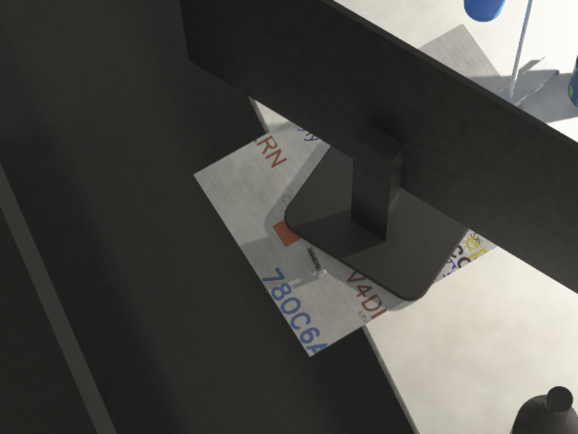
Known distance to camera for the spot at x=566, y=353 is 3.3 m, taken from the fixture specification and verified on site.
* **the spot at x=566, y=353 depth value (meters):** 3.3
